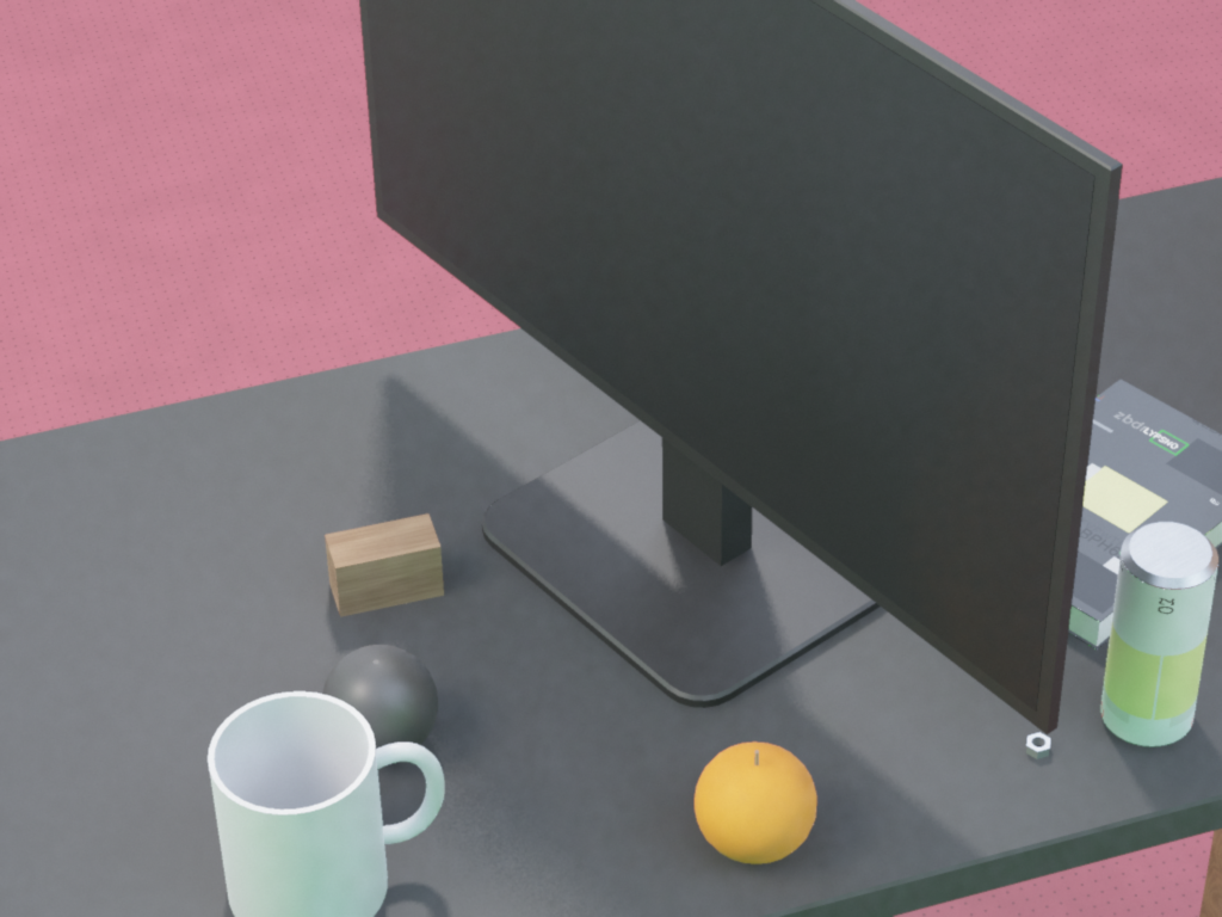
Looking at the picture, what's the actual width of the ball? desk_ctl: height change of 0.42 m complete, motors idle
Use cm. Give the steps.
Depth ≈ 175.3 cm
Opposite edges: (348, 654), (428, 735)
Apparent size = √((428 − 348)² + (735 − 654)²) = 114 px
Focal length ≈ 3100 px
Physical size = depth × apparent size ÷ focal length = 175.3 × 114 ÷ 3100 = 6.4 cm
